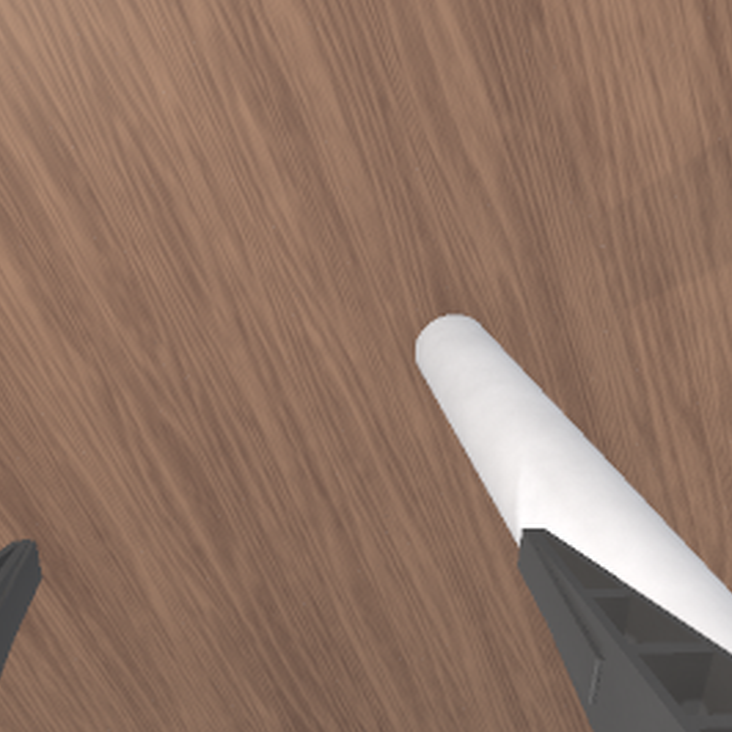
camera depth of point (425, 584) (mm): 945
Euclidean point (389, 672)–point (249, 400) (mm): 485
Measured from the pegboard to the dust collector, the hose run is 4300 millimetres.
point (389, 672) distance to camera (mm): 1001
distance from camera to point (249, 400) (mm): 795
